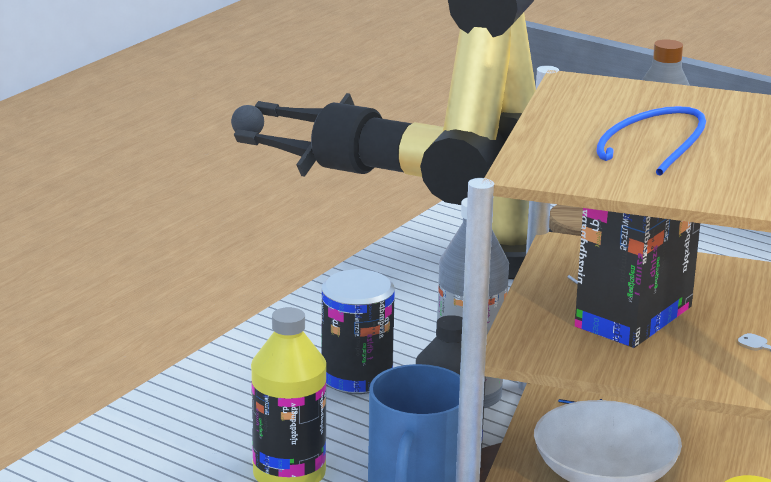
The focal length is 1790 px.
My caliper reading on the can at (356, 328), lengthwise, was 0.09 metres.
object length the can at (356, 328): 0.09 metres
